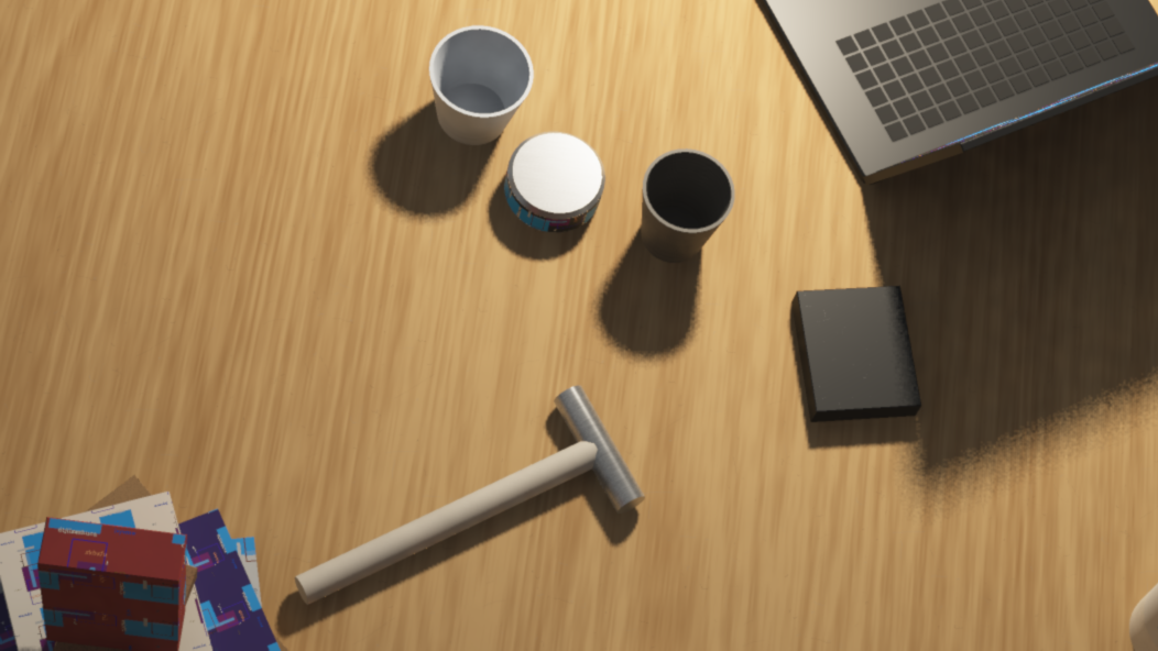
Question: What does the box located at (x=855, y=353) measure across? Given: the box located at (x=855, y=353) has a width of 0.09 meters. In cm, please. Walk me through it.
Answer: True size ≈ 9.0 cm (from the question)
So the width is 9.0 cm.
